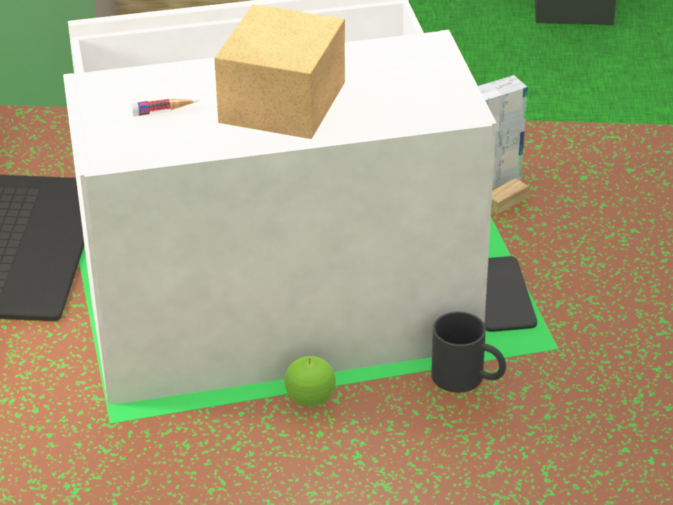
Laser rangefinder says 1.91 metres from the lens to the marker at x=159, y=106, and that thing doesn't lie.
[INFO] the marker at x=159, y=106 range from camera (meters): 1.91
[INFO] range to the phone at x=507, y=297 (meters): 2.17
